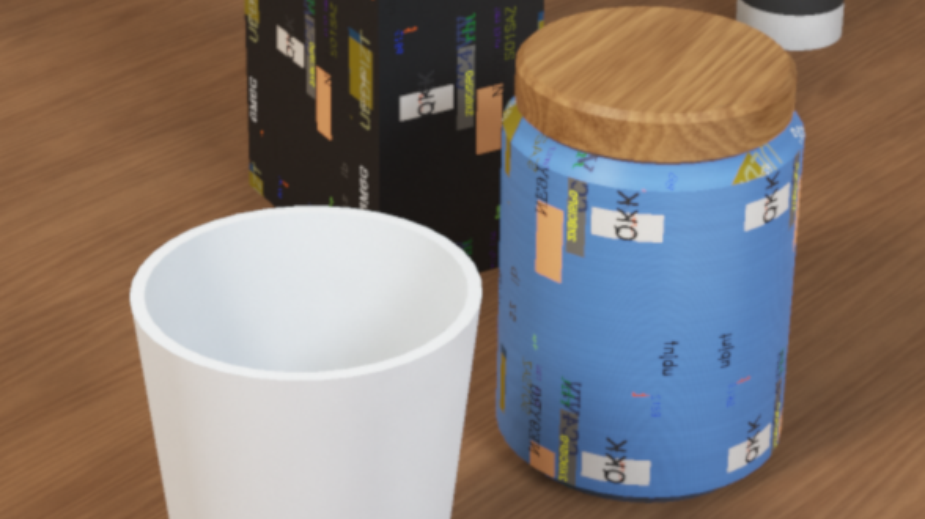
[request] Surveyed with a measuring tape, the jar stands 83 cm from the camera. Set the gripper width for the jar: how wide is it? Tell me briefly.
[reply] 11 cm
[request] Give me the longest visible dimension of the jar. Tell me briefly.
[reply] 19.1 cm end to end.
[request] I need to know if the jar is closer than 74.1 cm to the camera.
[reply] no
